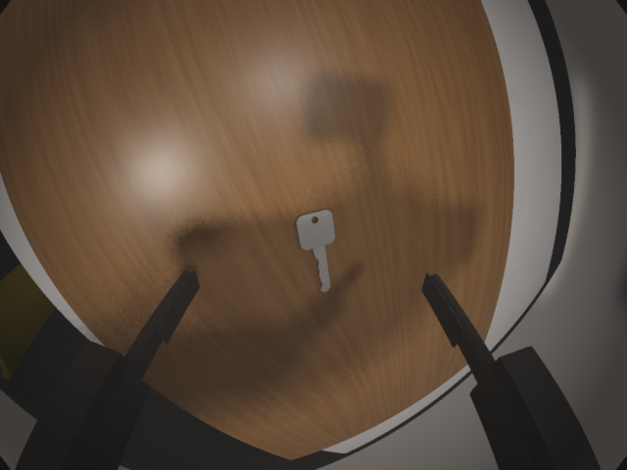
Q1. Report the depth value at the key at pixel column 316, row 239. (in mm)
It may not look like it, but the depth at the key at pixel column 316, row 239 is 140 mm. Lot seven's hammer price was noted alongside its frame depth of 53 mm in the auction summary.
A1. 140 mm

